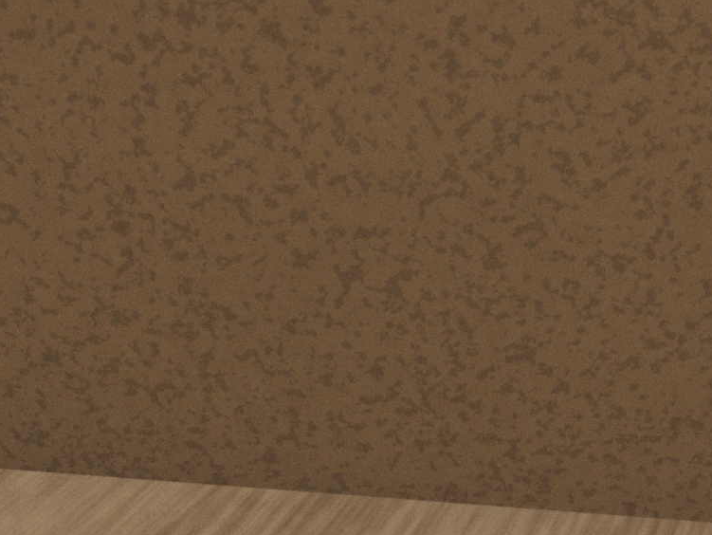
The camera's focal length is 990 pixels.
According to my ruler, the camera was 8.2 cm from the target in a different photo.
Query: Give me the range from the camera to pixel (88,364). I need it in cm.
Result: 19.7
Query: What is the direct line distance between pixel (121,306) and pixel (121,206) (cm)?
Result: 2.1
